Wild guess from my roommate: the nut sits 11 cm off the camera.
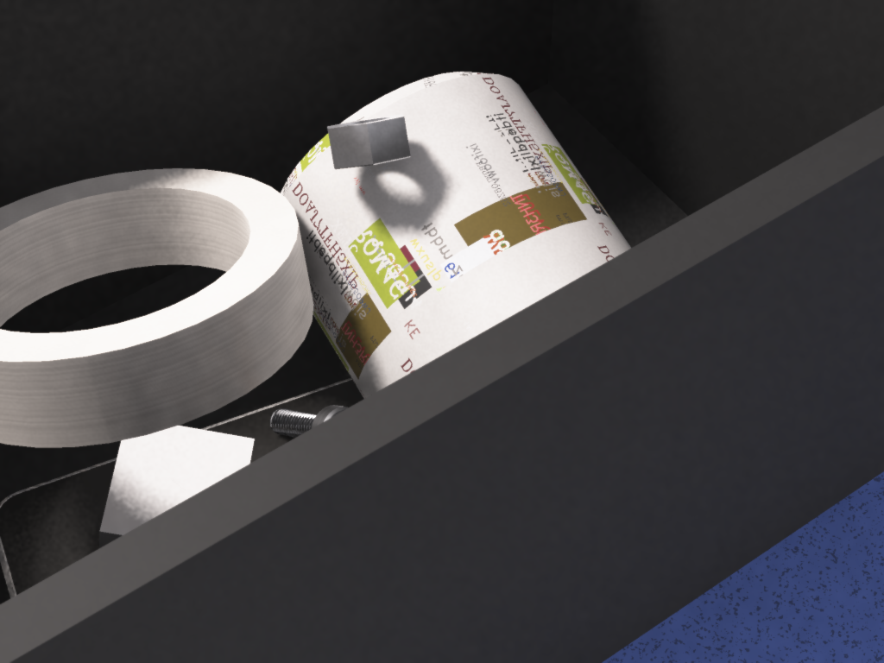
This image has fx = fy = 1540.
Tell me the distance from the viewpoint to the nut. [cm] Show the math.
Physical span ~ 1.9 cm
Endpoints: (330, 148), (407, 136)
Span in pixels = sqrt((407 - 330)**2 + (148 - 136)**2) = 78 px
Distance from the camera = focal length * physical span / span in pixels = 1540 * 1.9 / 78 = 37.5 cm
